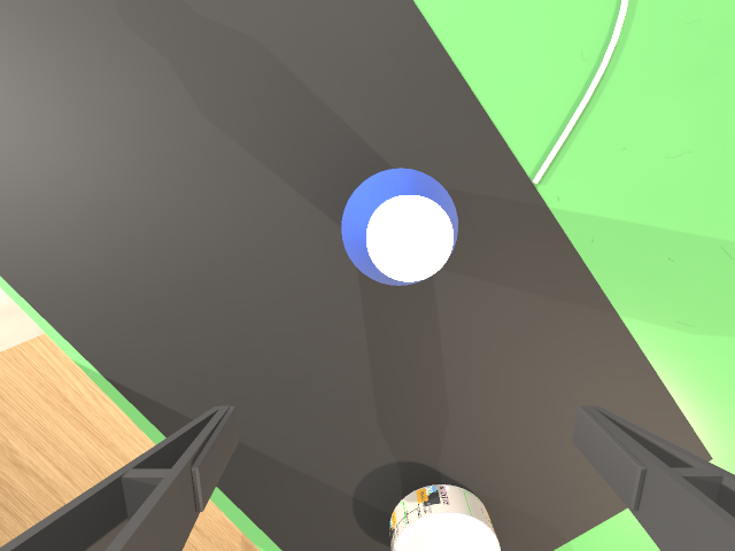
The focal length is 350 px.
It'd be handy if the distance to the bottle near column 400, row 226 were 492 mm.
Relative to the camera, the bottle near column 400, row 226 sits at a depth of 121 mm.
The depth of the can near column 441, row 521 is 265 mm.
